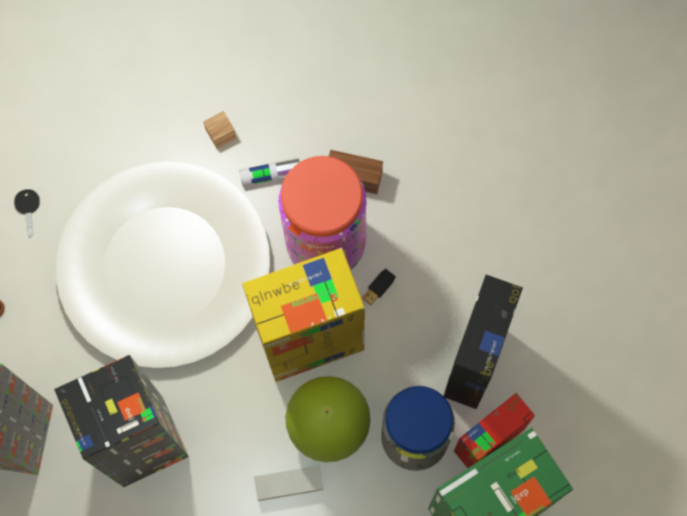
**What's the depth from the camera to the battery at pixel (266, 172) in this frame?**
Around 54.2 inches.

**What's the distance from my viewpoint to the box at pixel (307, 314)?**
Around 46.1 inches.

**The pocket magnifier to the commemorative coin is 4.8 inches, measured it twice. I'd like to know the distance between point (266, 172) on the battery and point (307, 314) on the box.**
Around 10 inches.

